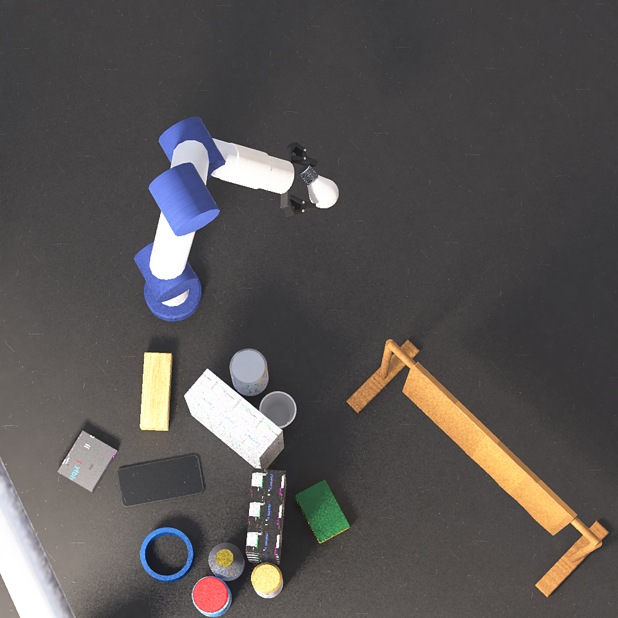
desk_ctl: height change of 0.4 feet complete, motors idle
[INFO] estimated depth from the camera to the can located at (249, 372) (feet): 11
